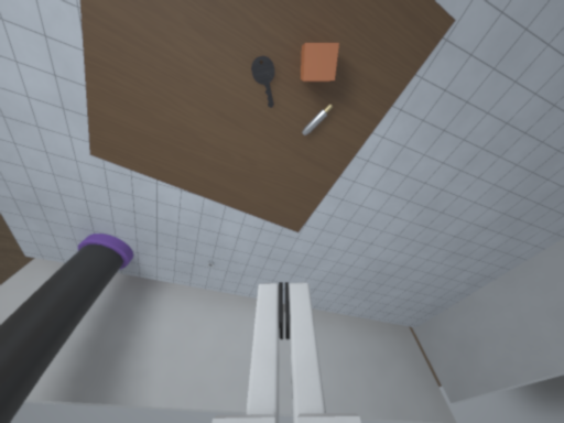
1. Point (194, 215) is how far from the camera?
Somewhere near 364 mm.
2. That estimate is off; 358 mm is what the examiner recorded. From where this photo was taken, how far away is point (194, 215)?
That's given as 358 mm.
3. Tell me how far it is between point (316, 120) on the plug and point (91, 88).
I get 278 mm.
